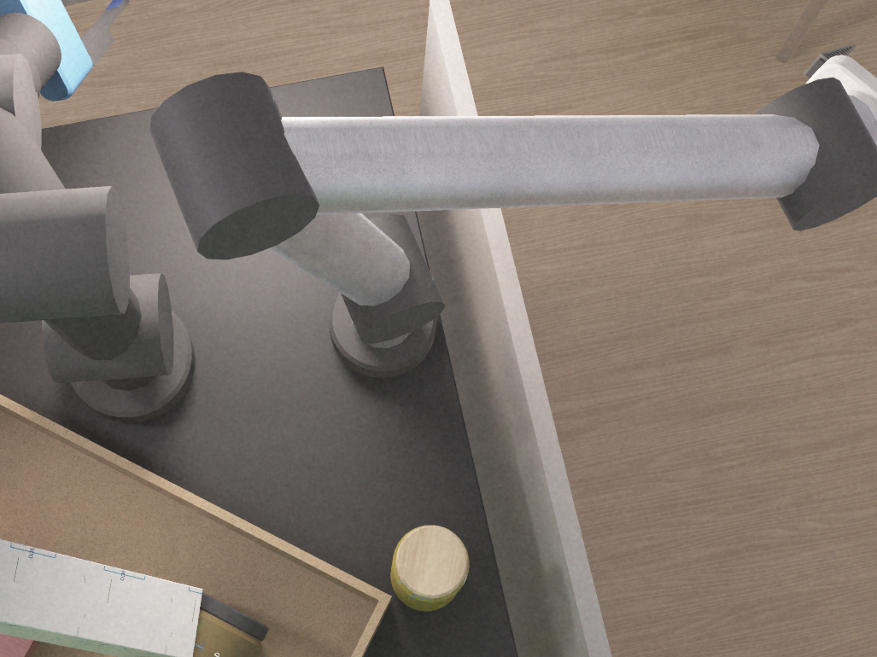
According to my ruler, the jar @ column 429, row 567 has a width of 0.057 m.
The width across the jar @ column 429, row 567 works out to 0.057 m.
